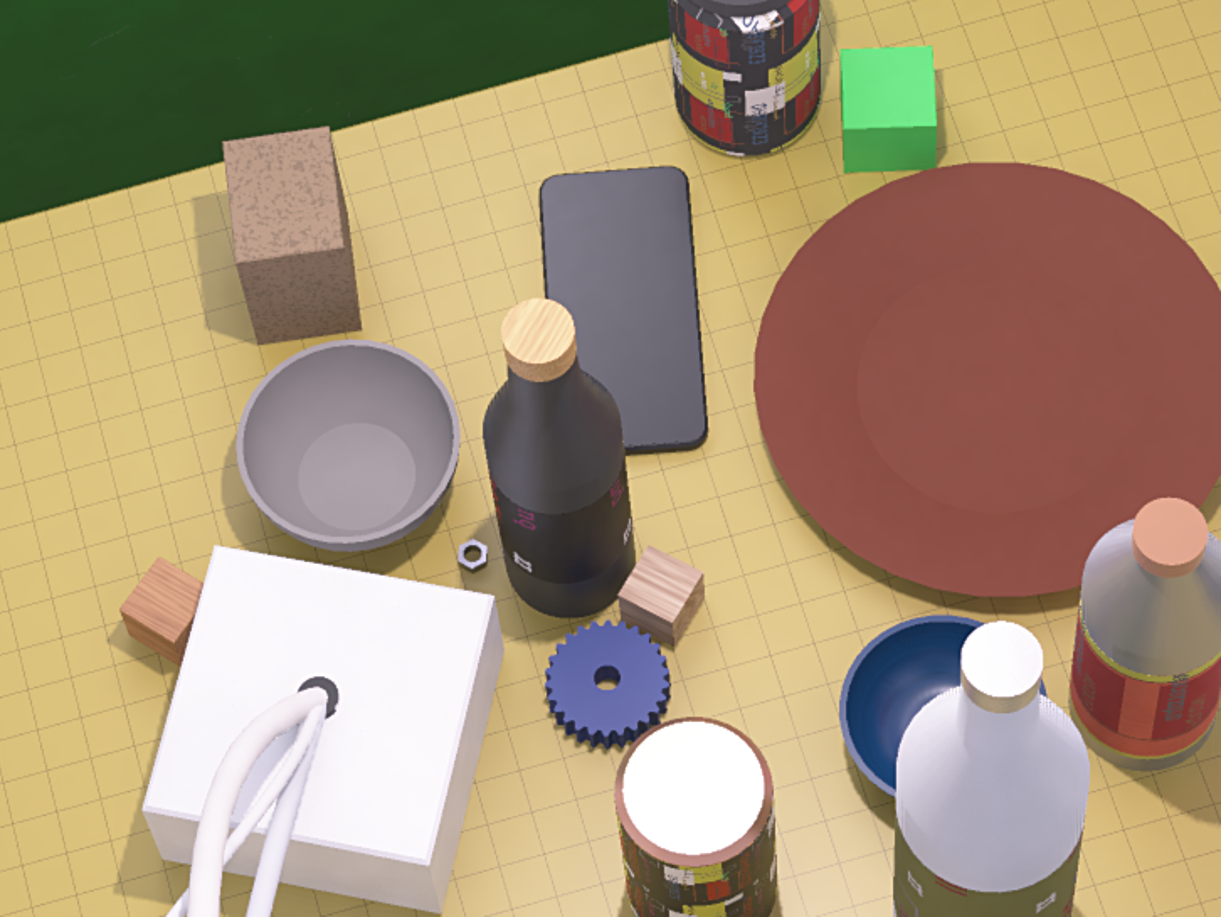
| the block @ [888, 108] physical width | 0.04 meters |
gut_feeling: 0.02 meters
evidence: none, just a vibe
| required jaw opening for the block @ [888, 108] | 0.04 meters |
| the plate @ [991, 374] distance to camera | 1.95 meters |
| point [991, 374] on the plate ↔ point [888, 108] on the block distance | 0.13 meters |
